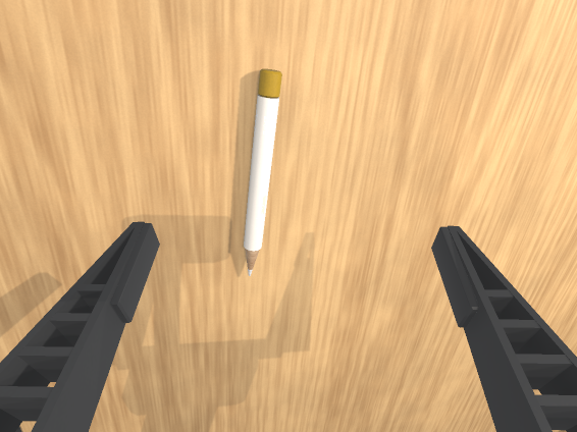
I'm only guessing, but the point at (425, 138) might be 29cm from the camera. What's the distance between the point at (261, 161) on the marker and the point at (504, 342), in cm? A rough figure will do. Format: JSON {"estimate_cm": 15}
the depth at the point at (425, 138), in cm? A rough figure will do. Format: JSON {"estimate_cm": 23}
